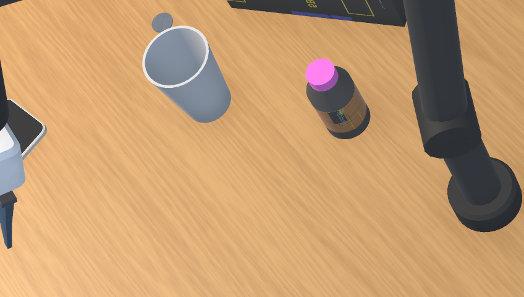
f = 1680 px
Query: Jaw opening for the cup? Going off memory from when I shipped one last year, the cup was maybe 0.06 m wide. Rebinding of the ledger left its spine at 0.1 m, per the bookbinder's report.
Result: 0.07 m
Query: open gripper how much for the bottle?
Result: 0.05 m
